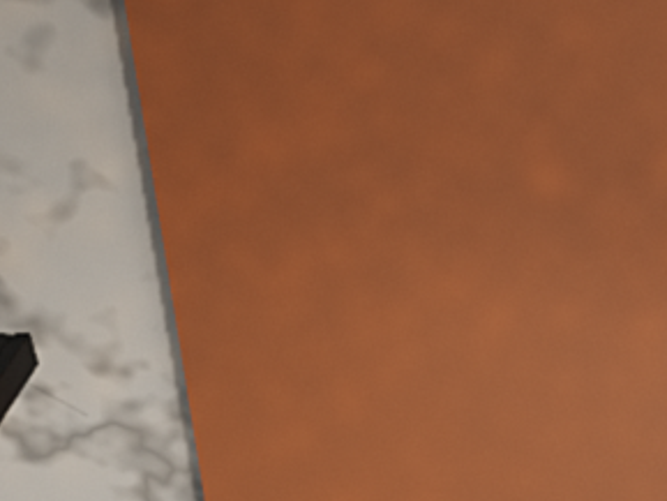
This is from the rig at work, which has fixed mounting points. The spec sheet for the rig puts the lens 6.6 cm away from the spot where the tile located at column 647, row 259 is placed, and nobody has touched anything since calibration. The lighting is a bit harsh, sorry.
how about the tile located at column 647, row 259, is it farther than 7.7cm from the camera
No
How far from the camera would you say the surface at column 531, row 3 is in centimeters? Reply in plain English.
5.6cm.
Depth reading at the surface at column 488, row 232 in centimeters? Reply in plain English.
Depth: 6.7cm.
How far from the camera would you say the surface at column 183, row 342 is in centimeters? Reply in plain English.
7.8cm.
